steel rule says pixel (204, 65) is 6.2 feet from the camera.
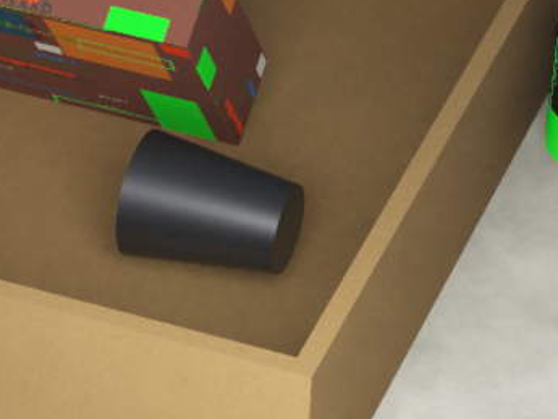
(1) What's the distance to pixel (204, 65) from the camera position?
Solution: 6.2 feet.
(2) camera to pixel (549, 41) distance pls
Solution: Approx. 6.6 feet.
